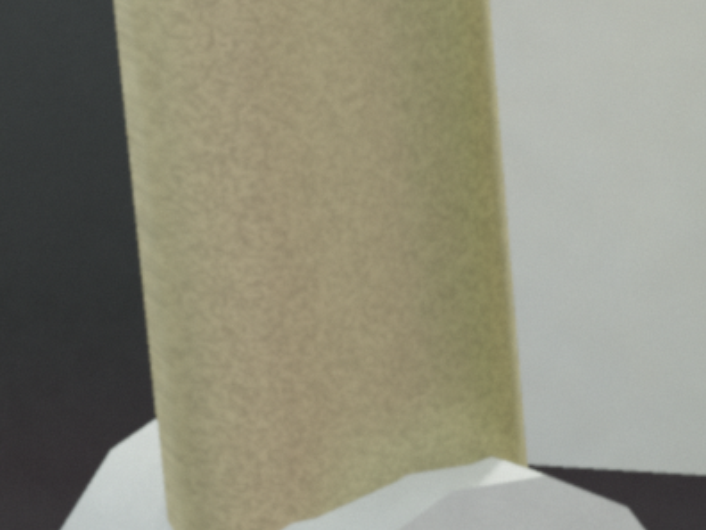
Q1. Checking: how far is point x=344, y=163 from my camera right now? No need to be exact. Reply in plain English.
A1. Point x=344, y=163 has a depth from the camera of 24 inches.

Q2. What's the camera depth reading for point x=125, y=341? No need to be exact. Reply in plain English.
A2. Point x=125, y=341 is at a depth of 60 inches.

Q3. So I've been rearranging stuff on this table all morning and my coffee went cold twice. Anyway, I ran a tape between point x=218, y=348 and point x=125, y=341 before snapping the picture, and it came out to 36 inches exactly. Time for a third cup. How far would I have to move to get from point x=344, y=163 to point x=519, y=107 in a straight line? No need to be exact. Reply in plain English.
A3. Going straight from point x=344, y=163 to point x=519, y=107 covers 6 inches.

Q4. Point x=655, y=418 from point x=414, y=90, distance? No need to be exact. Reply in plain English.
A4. Between point x=655, y=418 and point x=414, y=90, the distance is 6 inches.

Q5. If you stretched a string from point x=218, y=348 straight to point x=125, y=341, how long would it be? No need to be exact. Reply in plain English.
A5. Point x=218, y=348 and point x=125, y=341 are 36 inches apart.

